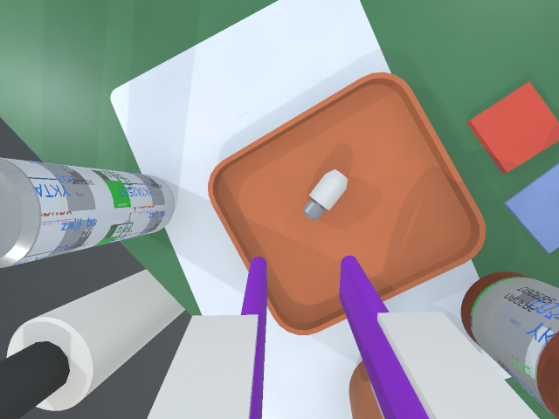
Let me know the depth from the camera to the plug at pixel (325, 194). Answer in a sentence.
It's 22 cm away.
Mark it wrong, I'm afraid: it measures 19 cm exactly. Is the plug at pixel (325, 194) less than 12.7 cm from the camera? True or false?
False.
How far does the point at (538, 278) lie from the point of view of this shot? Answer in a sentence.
That's 19.4 cm.
